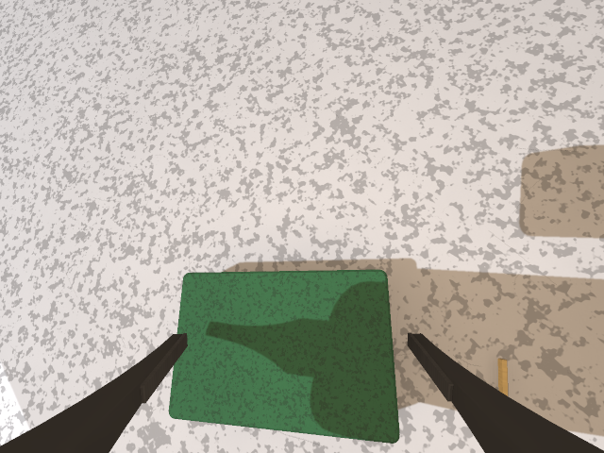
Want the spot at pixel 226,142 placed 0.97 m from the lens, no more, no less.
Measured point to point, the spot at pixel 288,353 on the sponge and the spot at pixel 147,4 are 0.31 m apart.
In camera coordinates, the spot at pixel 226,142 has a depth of 0.18 m.
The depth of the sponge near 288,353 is 0.11 m.
